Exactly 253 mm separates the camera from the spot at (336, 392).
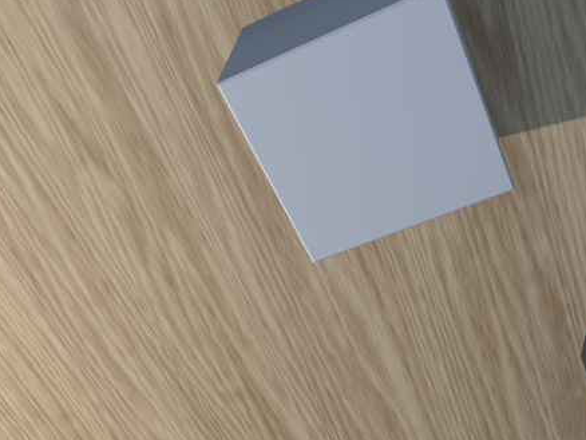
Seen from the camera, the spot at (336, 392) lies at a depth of 253 mm.
